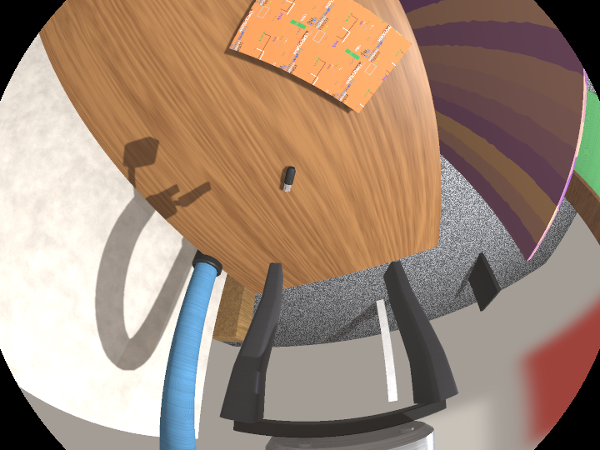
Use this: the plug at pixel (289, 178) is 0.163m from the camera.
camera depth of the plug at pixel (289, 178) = 0.163m
